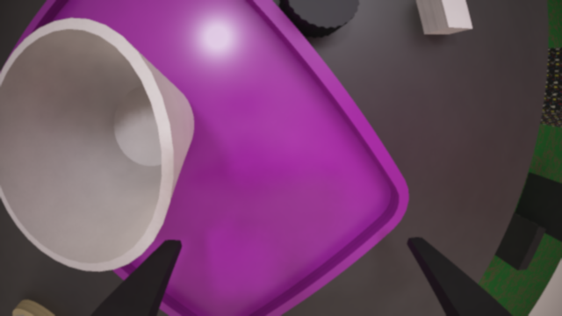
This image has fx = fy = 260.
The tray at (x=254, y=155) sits 14.5 cm from the camera.
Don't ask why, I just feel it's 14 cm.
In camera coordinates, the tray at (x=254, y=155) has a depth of 14.5 cm.
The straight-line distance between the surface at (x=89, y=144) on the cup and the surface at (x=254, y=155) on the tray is 9.1 cm.
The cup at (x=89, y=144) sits 10.2 cm from the camera.
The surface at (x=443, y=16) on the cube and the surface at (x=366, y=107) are 8.2 cm apart.
